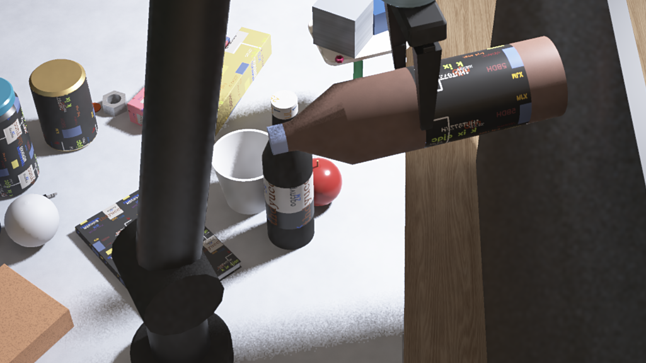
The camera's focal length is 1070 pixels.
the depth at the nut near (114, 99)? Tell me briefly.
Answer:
That's 60.1 inches.
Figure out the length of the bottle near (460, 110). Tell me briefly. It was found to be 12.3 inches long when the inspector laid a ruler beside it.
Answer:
No need to estimate: it's 12.3 inches.
